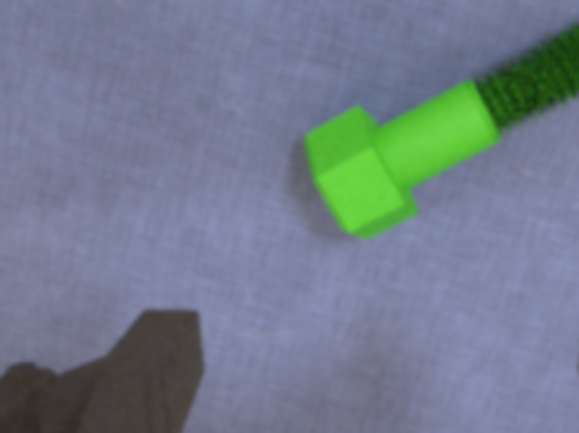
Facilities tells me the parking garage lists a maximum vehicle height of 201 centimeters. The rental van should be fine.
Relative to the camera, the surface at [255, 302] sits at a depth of 30 centimeters.
